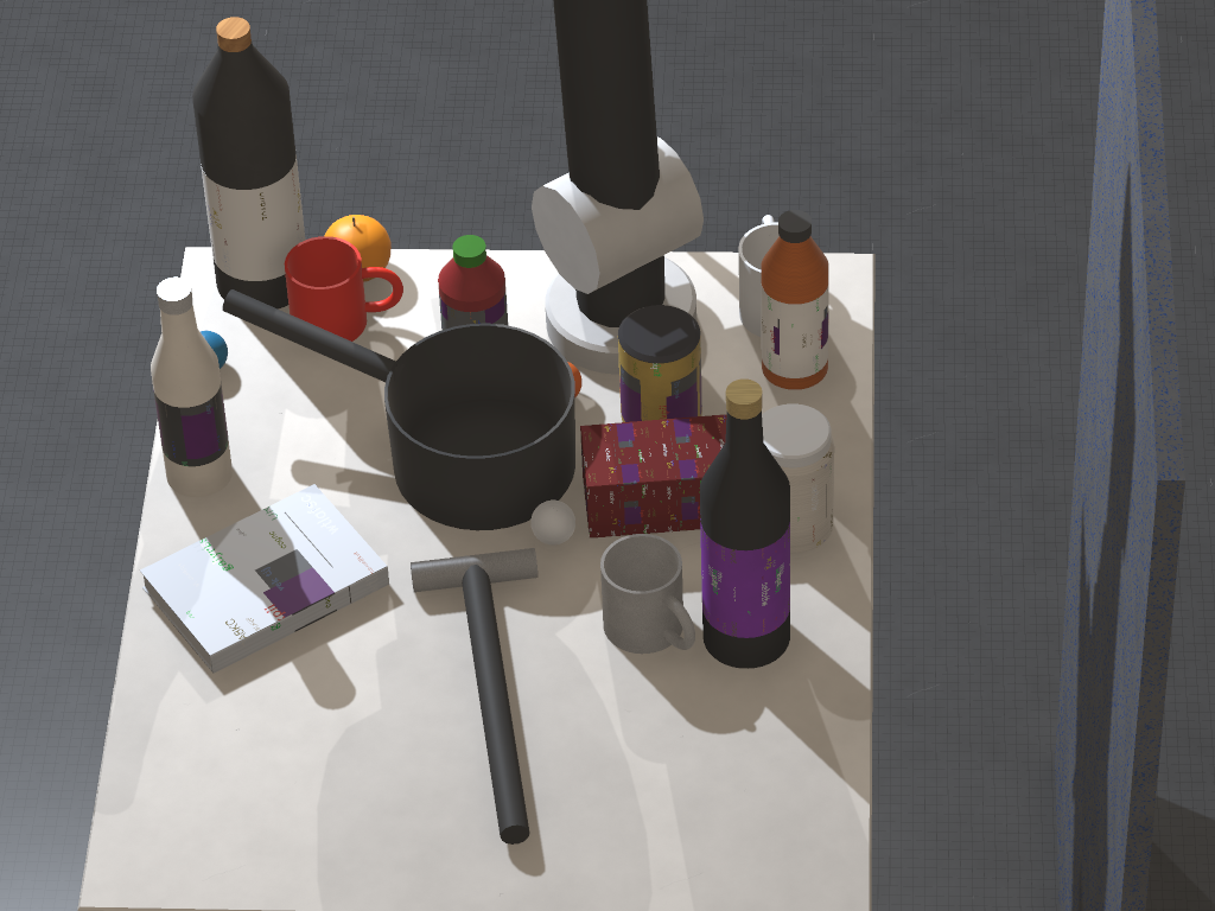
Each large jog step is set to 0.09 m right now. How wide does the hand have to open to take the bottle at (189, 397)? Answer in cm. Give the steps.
Depth ≈ 391.2 cm
Edge pixels: (154, 391), (219, 382)
Apparent span = √((219 − 154)² + (391 − 382)²) = 66 px
Focal length ≈ 4440 px
Real span = depth × apparent span ÷ focal length = 391.2 × 66 ÷ 4440 = 5.8 cm
